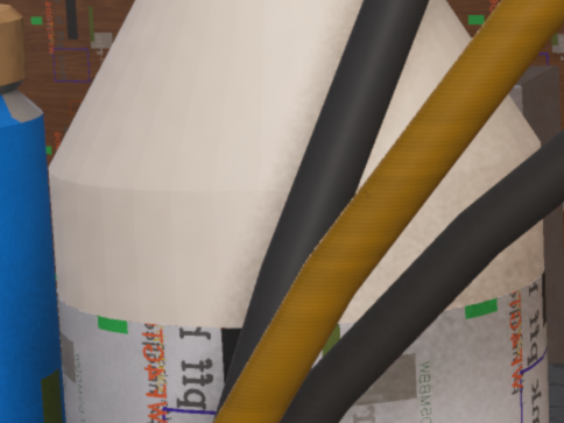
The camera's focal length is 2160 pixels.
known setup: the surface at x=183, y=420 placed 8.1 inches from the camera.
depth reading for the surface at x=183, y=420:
8.1 inches
